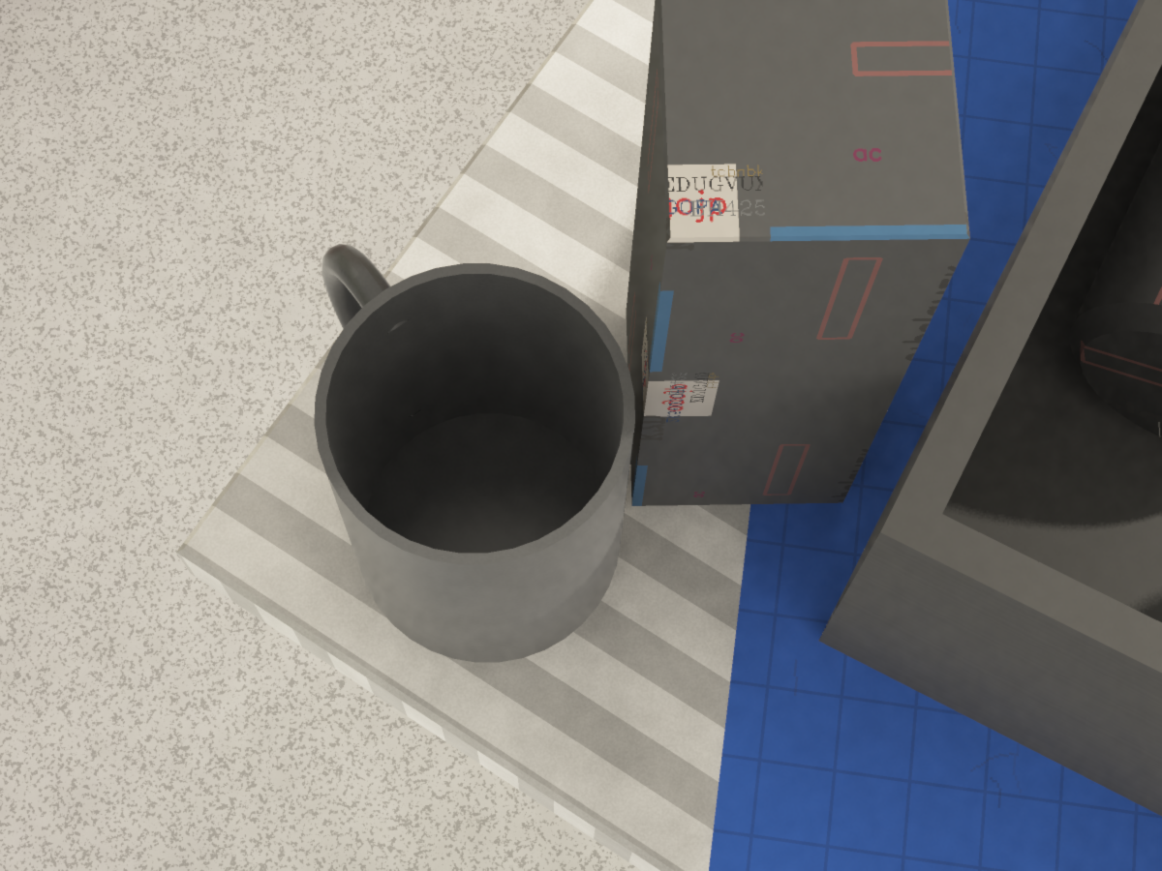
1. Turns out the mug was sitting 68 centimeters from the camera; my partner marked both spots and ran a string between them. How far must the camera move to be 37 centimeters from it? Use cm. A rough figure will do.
31 centimeters
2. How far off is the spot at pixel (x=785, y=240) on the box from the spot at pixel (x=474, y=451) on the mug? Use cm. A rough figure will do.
roughly 23 centimeters
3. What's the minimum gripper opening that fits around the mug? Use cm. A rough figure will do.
roughly 9 centimeters
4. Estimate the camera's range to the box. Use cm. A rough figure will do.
roughly 47 centimeters
